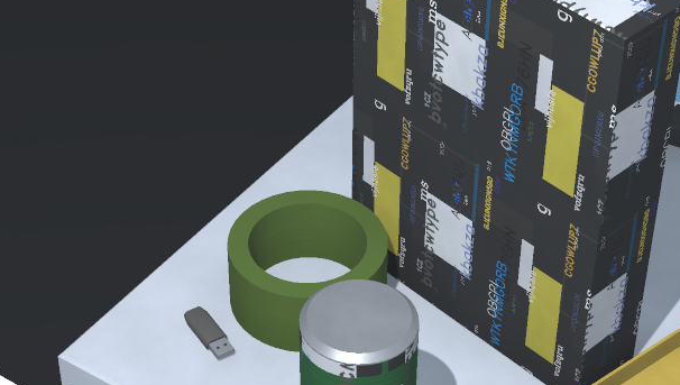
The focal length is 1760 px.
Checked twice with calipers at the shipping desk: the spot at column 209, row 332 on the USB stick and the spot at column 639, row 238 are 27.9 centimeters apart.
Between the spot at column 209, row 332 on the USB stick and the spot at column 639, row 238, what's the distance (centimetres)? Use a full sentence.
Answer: The 3D distance between the spot at column 209, row 332 on the USB stick and the spot at column 639, row 238 comes to 27.9 centimeters.
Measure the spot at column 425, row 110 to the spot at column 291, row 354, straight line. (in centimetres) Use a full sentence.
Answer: The distance from the spot at column 425, row 110 to the spot at column 291, row 354 is 18.1 centimeters.
